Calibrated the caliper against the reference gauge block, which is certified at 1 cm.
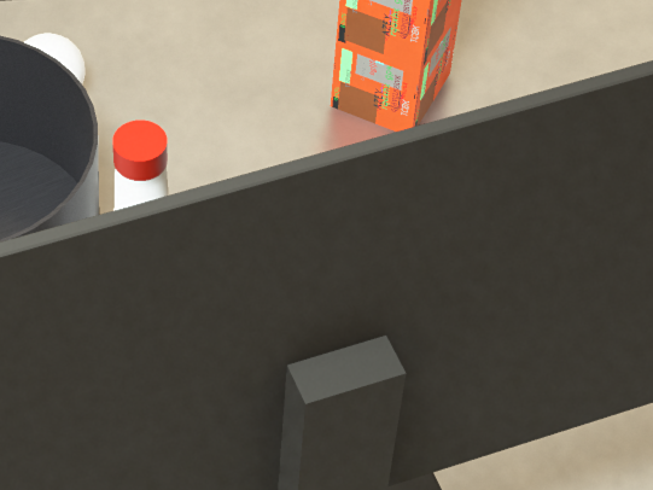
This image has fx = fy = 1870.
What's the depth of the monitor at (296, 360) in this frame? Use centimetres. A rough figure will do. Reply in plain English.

About 96 cm from the camera.

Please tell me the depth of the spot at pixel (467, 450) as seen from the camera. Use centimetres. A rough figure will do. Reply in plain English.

That's 112 cm.

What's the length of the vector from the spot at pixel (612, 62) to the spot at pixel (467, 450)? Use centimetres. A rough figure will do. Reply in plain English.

Close to 48 cm.

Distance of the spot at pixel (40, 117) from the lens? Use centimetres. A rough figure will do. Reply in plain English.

I'd say 137 cm.

